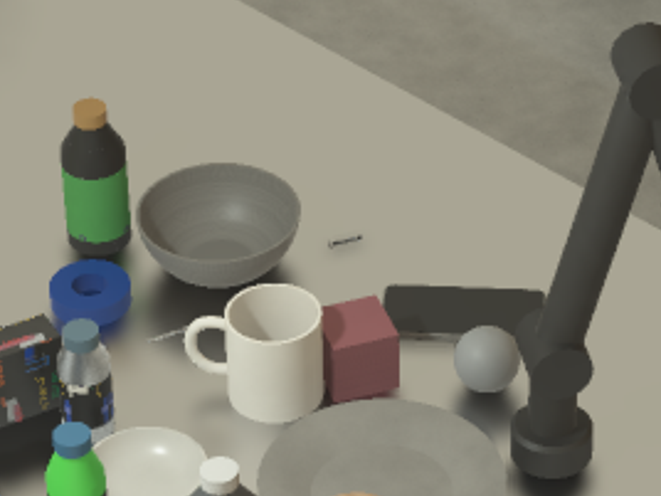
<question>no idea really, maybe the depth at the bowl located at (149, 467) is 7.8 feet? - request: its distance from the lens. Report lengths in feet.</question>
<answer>Depth: 9.4 feet.</answer>
